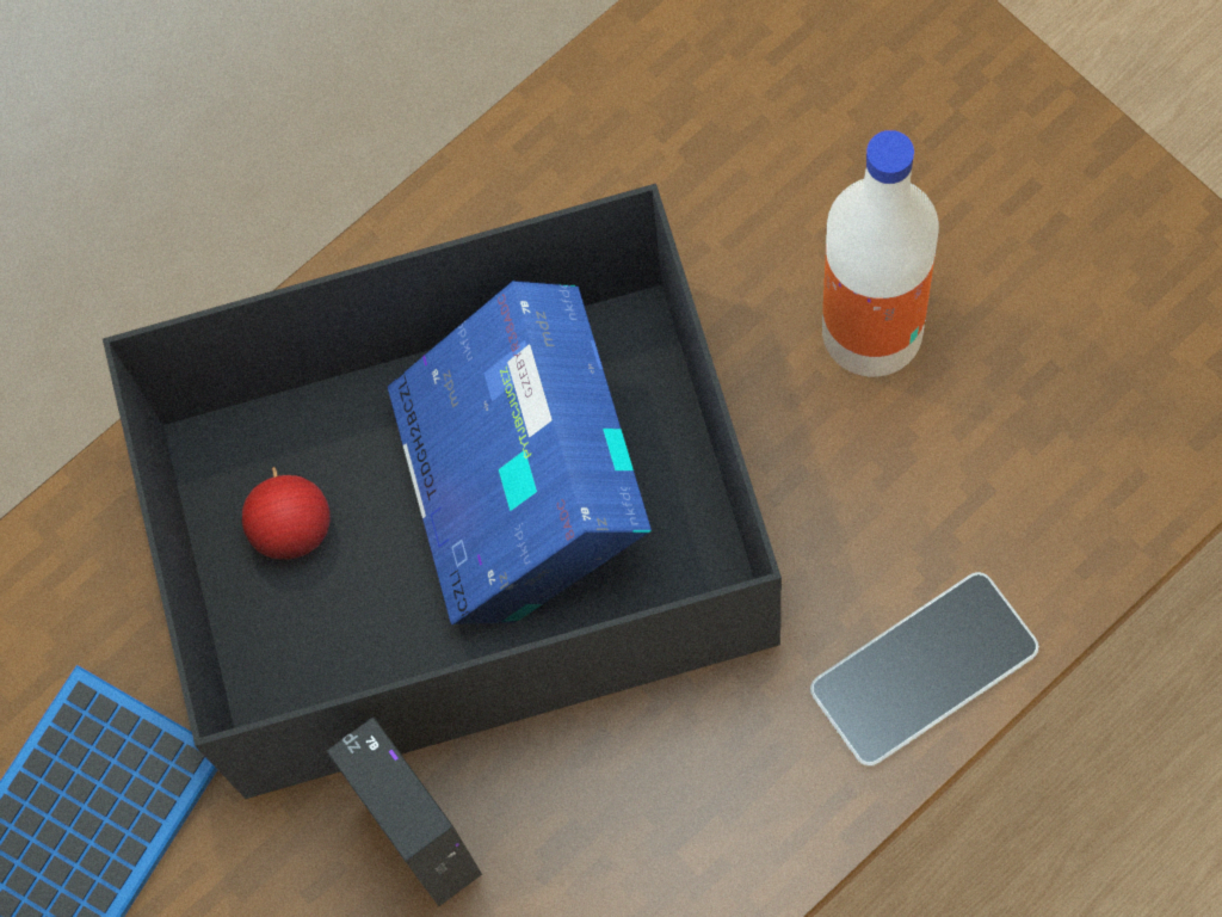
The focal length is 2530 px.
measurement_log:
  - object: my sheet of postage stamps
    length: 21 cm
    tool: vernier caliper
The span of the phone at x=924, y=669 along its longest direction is 16 cm.
